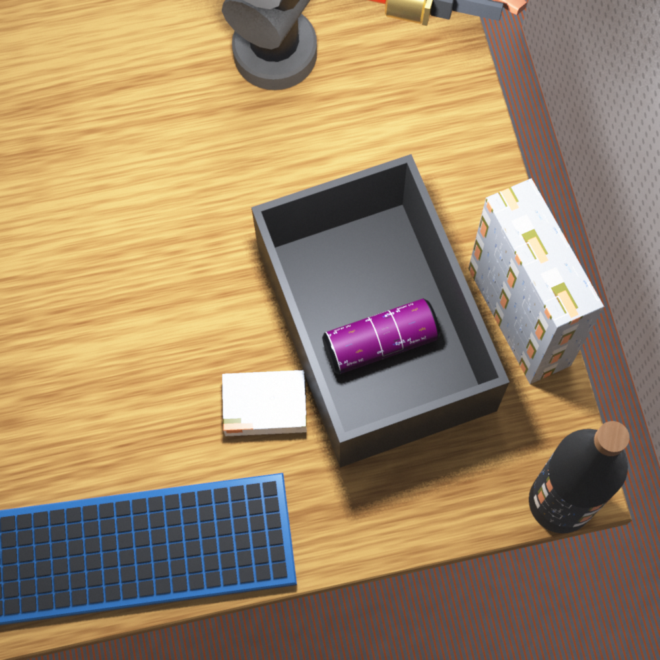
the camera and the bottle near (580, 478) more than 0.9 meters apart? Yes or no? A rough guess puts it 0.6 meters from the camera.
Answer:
Yes
